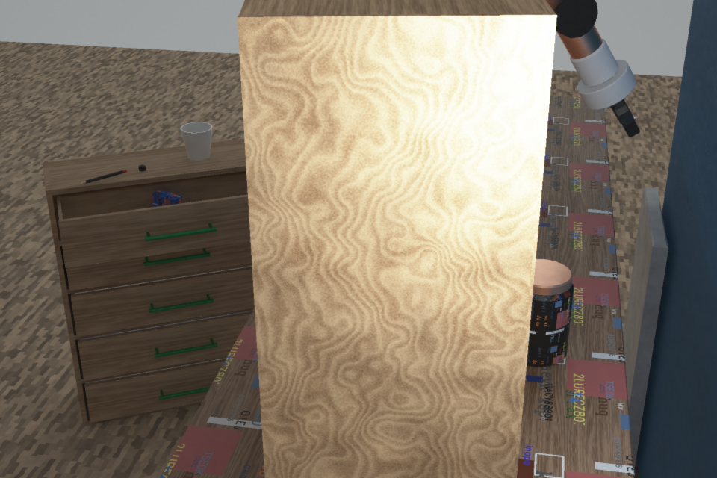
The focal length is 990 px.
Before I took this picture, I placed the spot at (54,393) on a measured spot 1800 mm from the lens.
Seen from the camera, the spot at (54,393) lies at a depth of 1800 mm.
